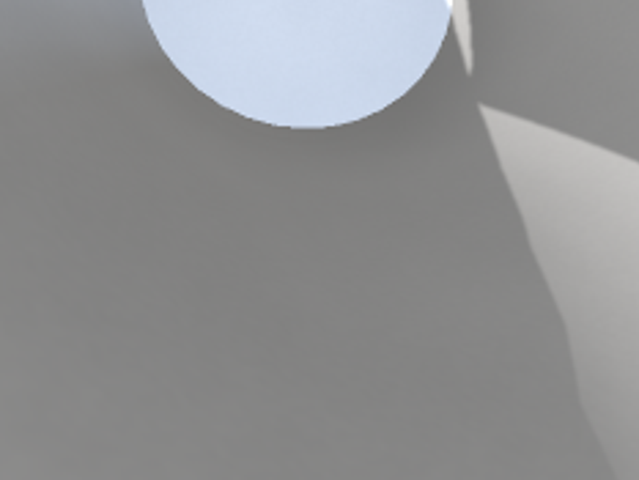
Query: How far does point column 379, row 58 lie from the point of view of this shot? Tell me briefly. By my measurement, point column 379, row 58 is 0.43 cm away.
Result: That 0.43 cm doesn't fit this picture. I'd estimate 10.3 cm.
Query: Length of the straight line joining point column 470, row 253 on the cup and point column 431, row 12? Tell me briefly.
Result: My estimate is 6.7 cm.
